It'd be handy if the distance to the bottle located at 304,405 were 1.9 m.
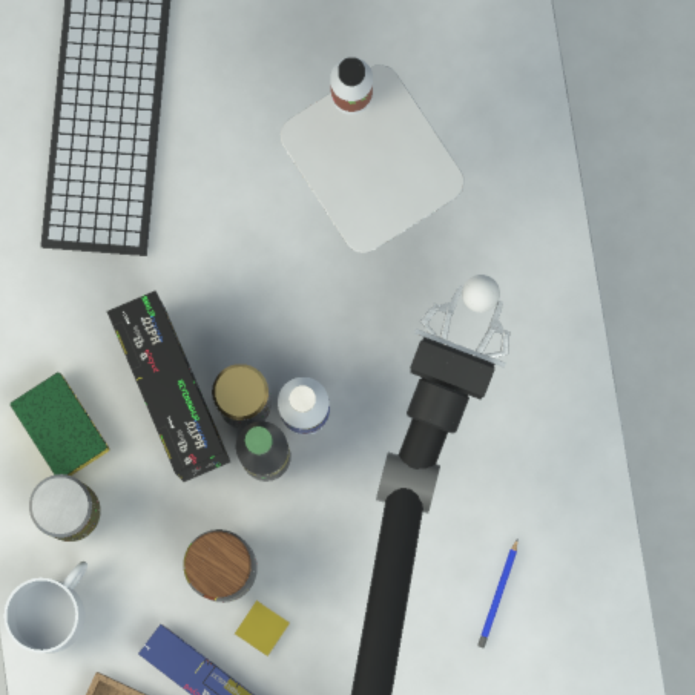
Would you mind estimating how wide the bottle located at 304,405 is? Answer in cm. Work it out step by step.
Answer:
Depth ≈ 298.1 cm
Edges: (278, 406), (329, 406)
Apparent span = 329 - 278 = 51 px
Focal length ≈ 2550 px
Real span = depth × apparent span / focal length = 298.1 × 51 / 2550 = 6.0 cm
